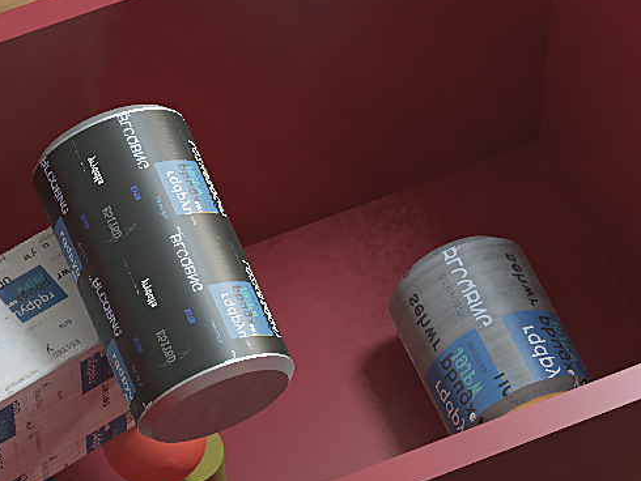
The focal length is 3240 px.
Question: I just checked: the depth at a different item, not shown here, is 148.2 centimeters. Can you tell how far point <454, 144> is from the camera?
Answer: 149.6 centimeters

